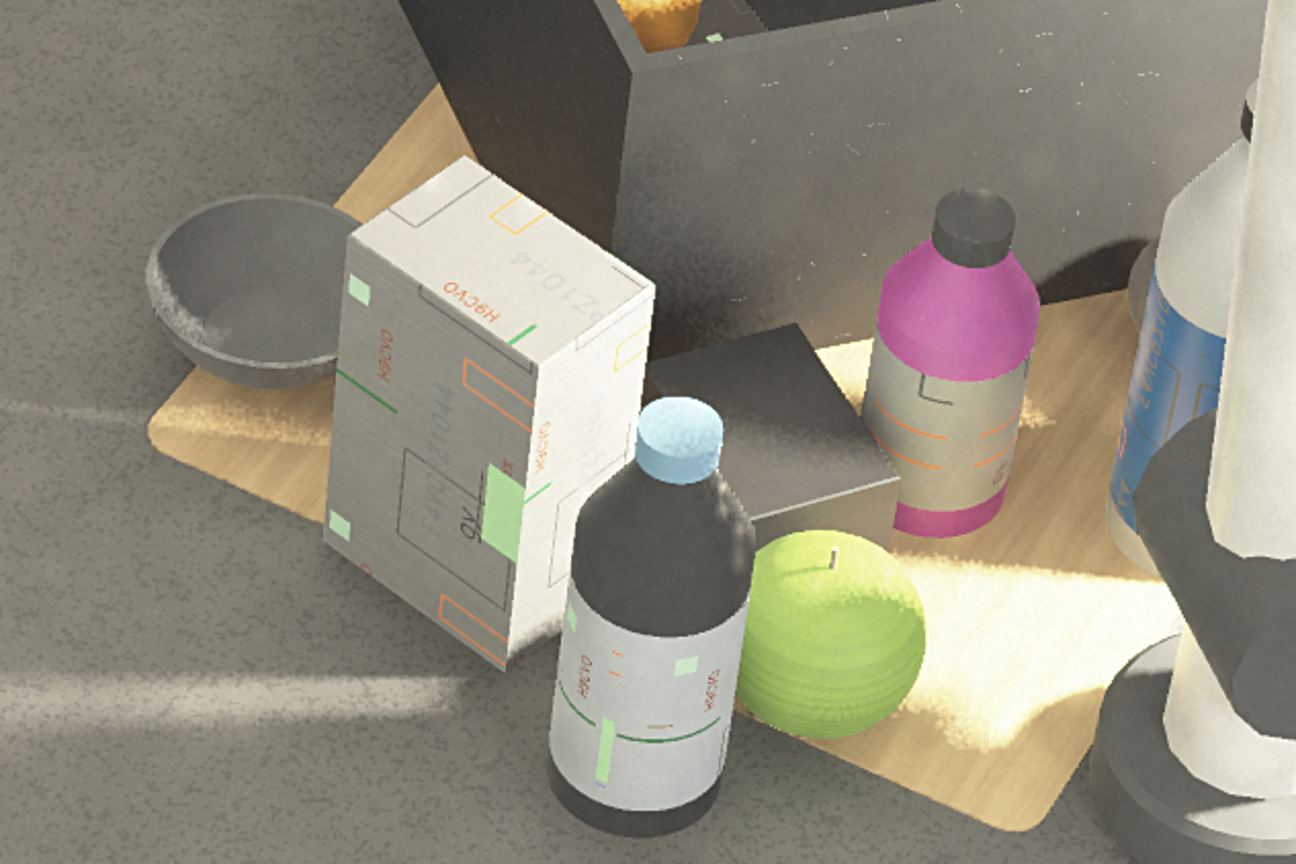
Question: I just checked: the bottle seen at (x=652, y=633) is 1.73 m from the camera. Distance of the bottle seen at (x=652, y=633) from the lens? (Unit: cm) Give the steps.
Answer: Depth ~ 173.0 cm (your figure)
No estimate is needed, so the answer is 173.0 cm.
